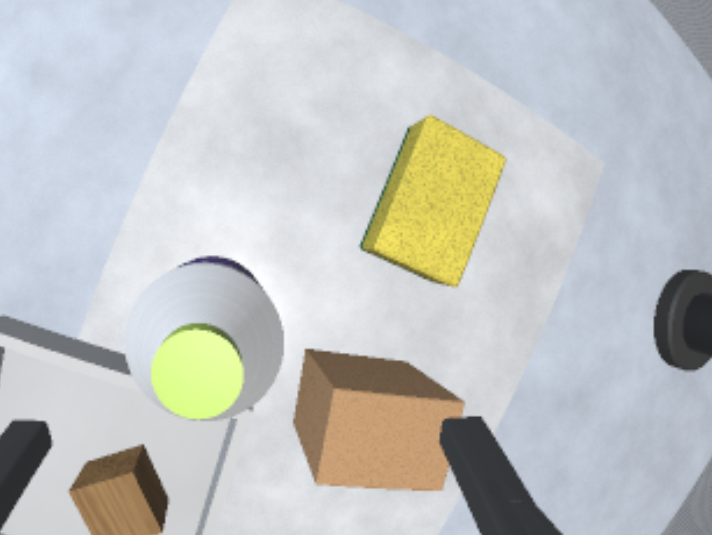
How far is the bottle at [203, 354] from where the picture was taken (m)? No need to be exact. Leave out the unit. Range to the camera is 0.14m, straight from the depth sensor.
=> 0.14
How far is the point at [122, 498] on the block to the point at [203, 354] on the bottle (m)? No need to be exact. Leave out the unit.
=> 0.15
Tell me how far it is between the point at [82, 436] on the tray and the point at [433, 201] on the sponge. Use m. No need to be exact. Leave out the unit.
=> 0.24
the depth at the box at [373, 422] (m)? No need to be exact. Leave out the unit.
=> 0.22
